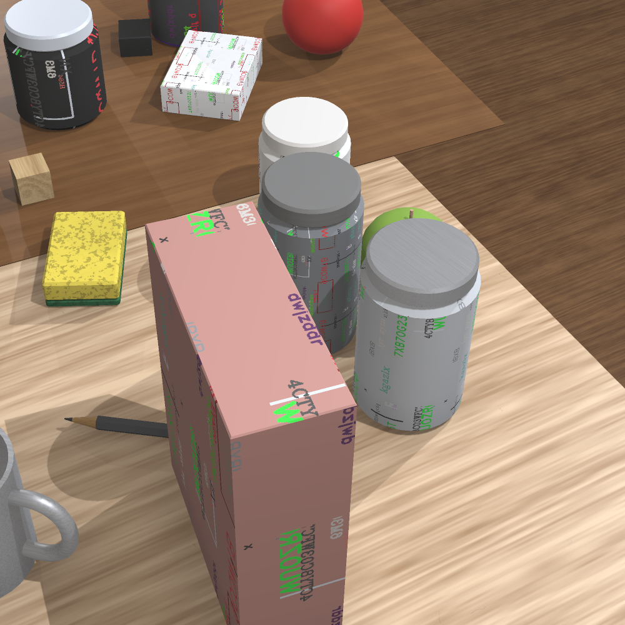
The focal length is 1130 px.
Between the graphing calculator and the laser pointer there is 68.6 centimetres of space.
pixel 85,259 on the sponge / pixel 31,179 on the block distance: 11.3 centimetres.
